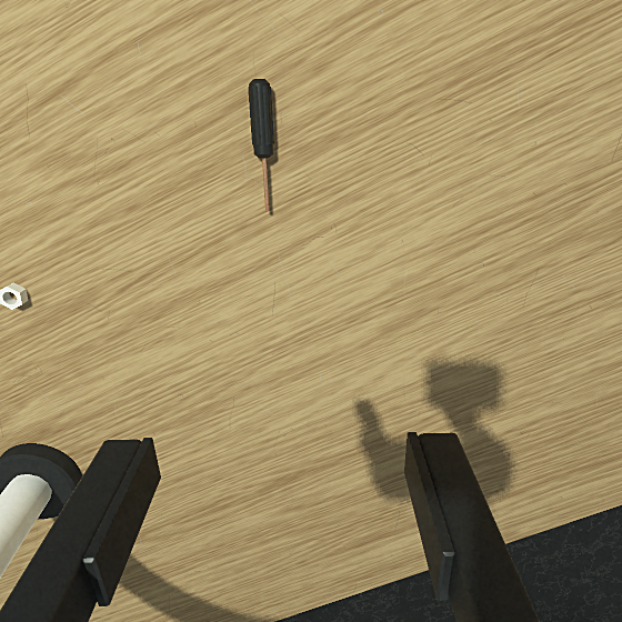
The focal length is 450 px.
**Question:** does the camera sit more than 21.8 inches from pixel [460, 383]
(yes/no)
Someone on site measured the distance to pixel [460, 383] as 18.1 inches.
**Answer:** no

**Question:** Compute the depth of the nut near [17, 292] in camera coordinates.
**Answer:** The depth is 15.6 inches.

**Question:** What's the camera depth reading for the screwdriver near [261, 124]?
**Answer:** The depth is 13.5 inches.

